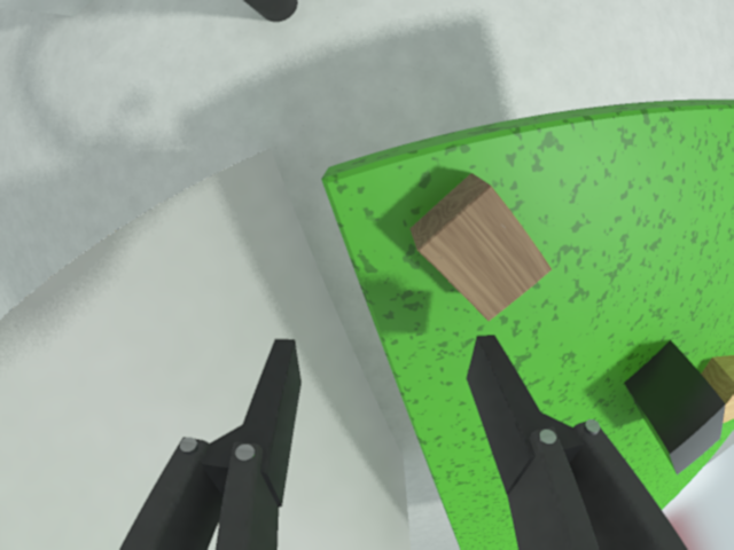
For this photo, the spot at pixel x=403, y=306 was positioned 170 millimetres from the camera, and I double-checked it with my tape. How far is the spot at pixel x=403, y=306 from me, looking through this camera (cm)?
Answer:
17 centimetres.
